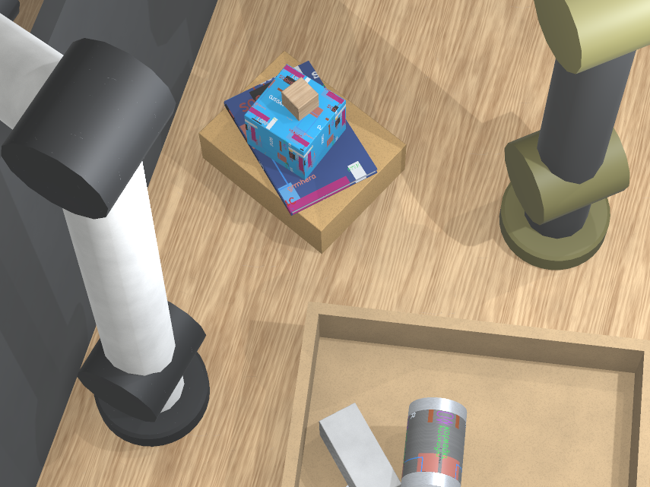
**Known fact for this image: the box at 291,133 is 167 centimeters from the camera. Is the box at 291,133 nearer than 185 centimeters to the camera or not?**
yes

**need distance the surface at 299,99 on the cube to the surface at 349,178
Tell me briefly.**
11 centimeters

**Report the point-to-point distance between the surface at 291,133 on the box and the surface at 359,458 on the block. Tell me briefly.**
Straight line: 32 centimeters.

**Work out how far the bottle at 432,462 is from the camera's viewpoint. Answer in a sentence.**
It's 158 centimeters away.

